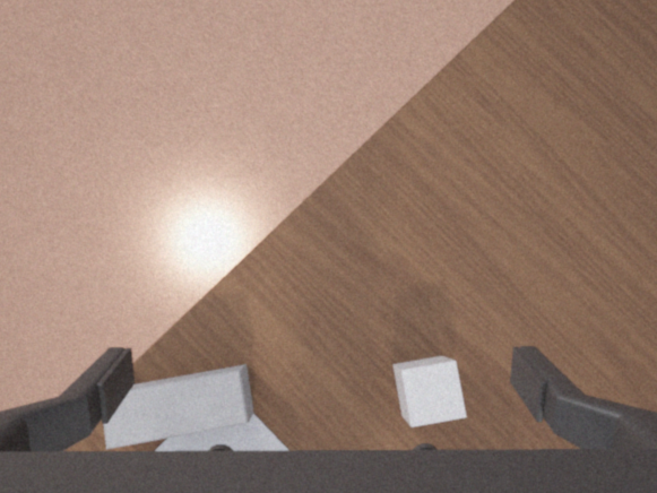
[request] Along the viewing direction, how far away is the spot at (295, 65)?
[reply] I'd estimate 54.1in.
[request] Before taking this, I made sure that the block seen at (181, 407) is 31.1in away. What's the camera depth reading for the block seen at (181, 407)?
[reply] According to the information above, 31.1in.
